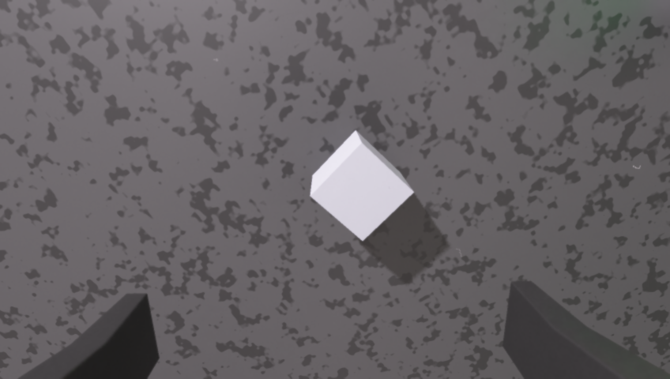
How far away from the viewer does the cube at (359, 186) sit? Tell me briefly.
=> Roughly 16 centimetres from the viewpoint.
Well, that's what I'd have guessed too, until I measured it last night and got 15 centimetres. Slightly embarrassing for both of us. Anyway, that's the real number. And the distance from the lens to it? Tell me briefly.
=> Based on your figure, 15 centimetres.
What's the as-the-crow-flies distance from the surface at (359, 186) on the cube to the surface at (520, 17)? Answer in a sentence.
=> I get 10 centimetres.
